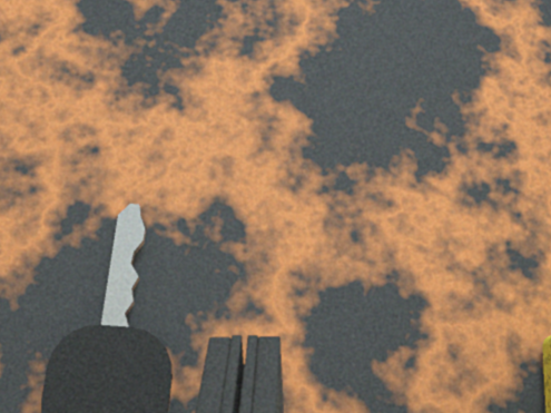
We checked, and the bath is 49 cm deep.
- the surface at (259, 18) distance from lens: 19 cm
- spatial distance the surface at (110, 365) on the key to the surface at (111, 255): 3 cm
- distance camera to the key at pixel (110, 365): 15 cm
